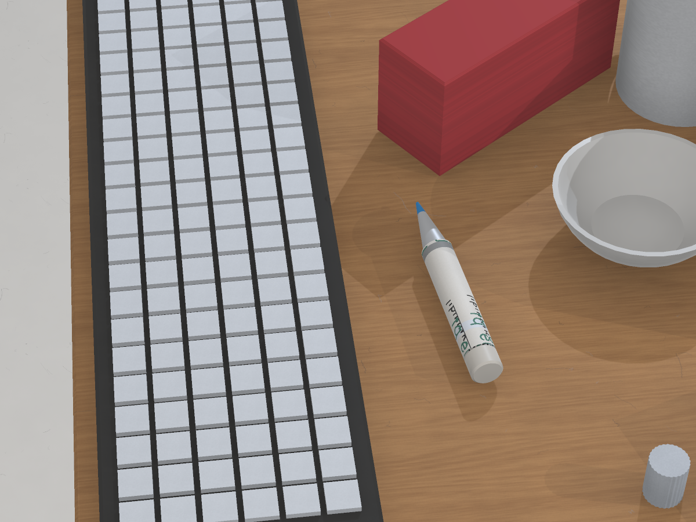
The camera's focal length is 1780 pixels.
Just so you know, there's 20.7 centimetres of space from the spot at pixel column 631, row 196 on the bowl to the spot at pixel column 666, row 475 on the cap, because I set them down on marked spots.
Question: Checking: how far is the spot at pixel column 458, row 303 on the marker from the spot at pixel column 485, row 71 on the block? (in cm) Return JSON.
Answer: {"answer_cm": 13.9}

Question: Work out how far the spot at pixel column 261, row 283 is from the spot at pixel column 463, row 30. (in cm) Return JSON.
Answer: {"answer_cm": 18.5}

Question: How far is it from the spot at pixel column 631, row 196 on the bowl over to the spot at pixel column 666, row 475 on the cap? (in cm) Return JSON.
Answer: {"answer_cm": 20.7}

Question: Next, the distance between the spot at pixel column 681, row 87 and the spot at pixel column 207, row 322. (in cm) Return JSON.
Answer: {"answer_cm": 30.8}

